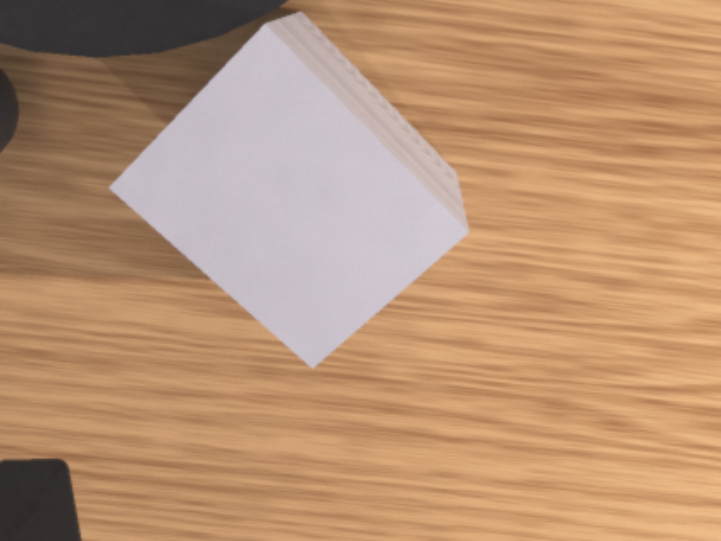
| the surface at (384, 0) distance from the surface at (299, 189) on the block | 7 centimetres. |
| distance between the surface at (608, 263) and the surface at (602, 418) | 5 centimetres. |
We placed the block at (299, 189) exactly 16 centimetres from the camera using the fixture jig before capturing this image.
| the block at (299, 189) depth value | 16 centimetres. |
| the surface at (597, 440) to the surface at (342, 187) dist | 14 centimetres. |
